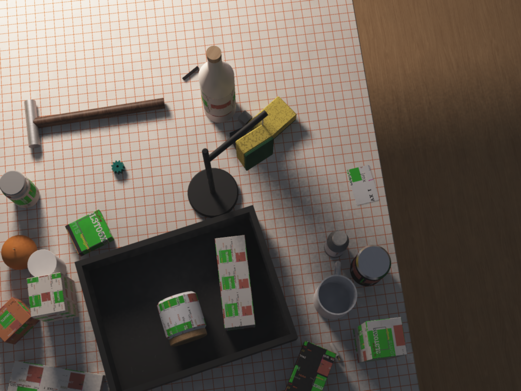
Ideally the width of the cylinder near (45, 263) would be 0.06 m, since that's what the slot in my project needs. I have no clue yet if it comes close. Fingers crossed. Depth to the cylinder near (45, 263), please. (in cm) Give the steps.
Real span ≈ 5.1 cm
Edge pixels: (45, 250), (47, 274)
Span in the image = √((47 − 45)² + (274 − 250)²) = 24 px
Focal length ≈ 770 px
Distance = focal length × real span ÷ span in the image = 770 × 5.1 ÷ 24 = 163.6 cm
